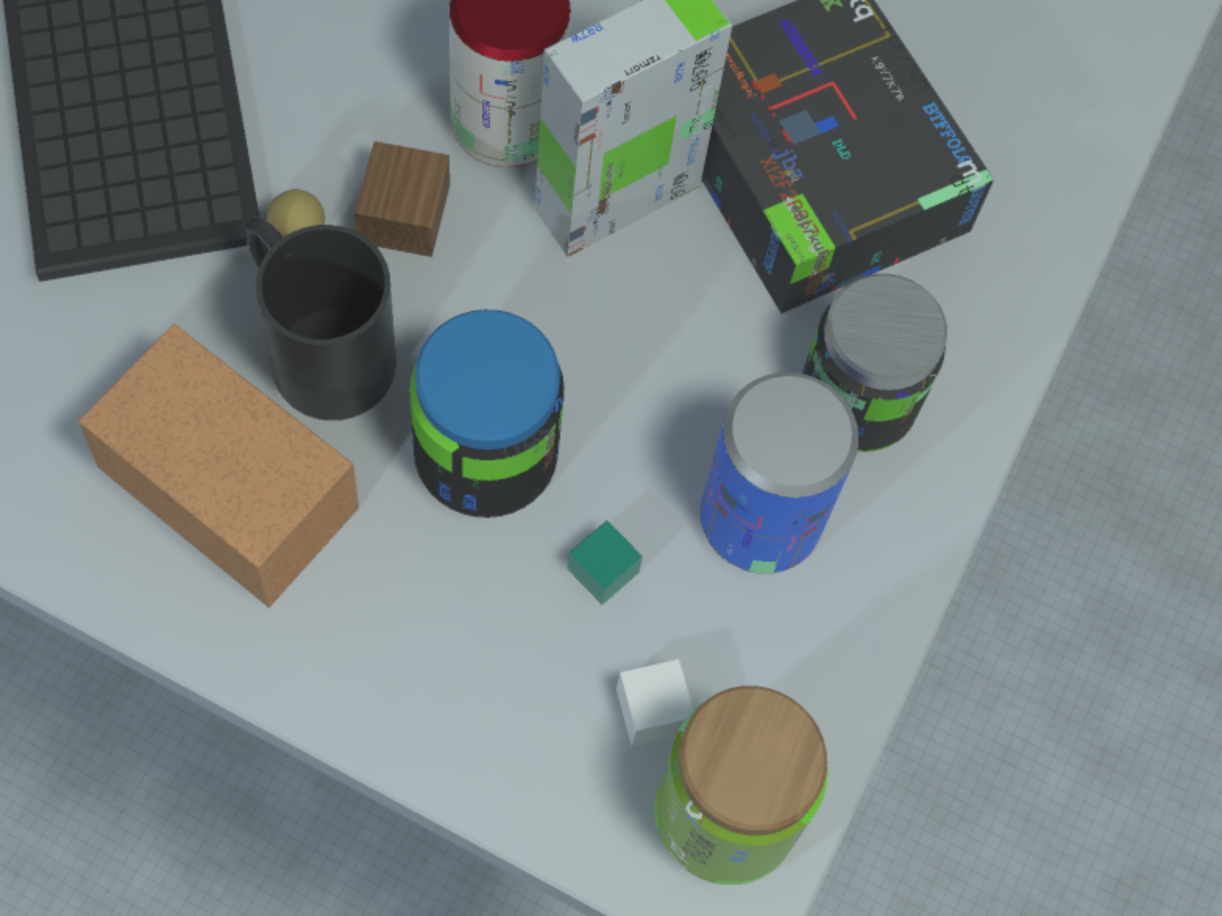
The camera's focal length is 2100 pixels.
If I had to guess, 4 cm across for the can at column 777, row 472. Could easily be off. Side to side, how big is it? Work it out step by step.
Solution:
Depth ≈ 102.7 cm
Opposite edges: (714, 452), (839, 493)
Size in pixels = √((839 - 714)² + (493 - 452)²) = 132 px
Actual size = depth × size in pixels / focal length = 102.7 × 132 / 2100 = 6.5 cm
